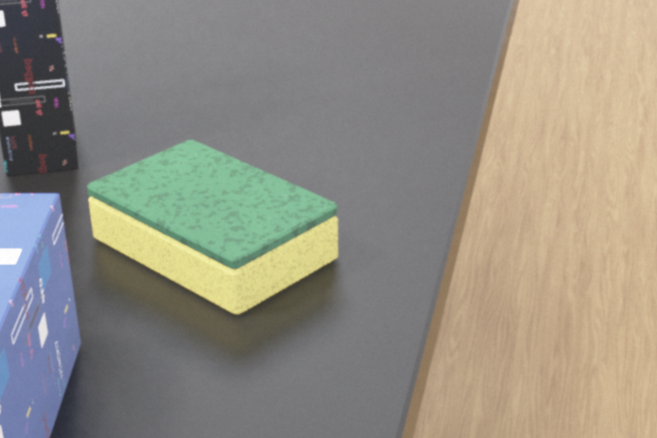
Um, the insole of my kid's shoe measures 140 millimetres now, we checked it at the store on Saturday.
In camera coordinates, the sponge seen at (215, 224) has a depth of 549 millimetres.
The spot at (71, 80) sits 765 millimetres from the camera.
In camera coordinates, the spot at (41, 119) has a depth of 643 millimetres.
